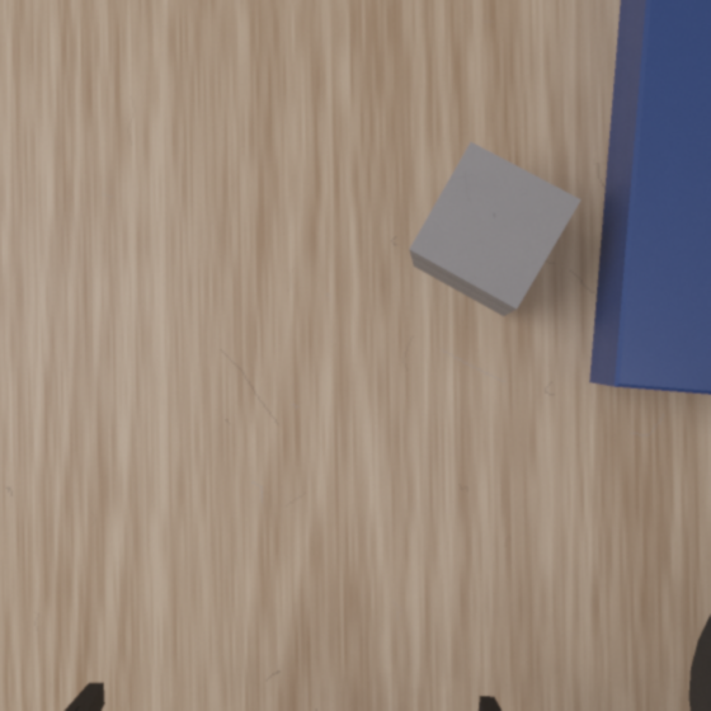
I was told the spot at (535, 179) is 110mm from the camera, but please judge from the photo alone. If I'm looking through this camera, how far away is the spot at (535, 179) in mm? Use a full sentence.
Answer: In camera coordinates, the spot at (535, 179) has a depth of 133mm.
